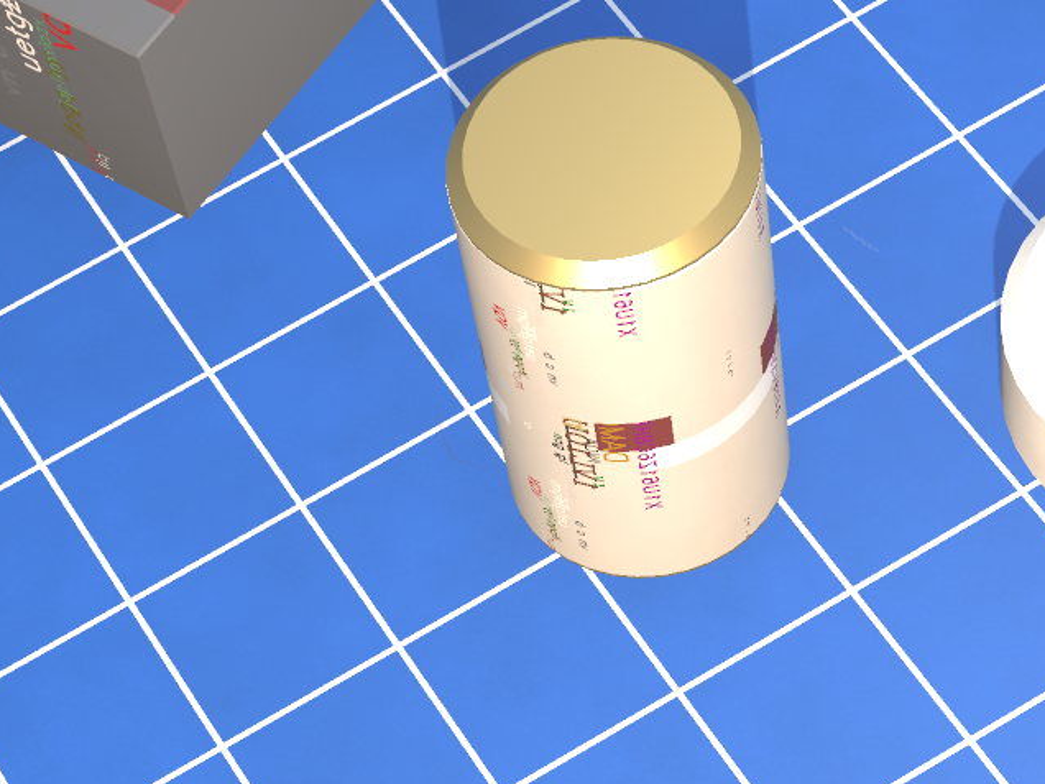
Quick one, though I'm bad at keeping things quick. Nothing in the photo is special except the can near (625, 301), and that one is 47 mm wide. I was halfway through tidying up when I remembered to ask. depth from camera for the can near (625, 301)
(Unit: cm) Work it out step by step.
Actual size ≈ 4.7 cm (given)
Opposite edges: (478, 336), (773, 277)
Size in the image = sqrt((773 - 478)^2 + (336 - 277)^2) = 301 px
Focal length ≈ 3580 px
Distance = focal length * actual size / size in the image = 3580 * 4.7 / 301 = 55.9 cm
